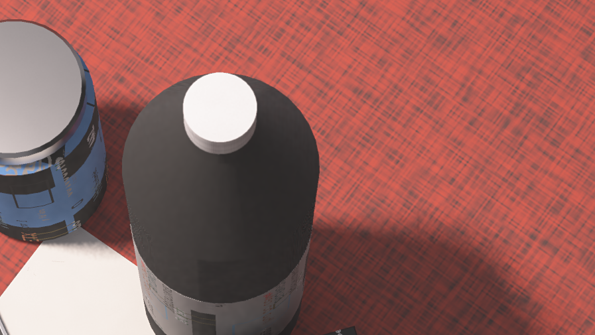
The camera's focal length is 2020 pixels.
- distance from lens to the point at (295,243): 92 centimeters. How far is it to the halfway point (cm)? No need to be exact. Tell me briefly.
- That would be 46 centimeters.
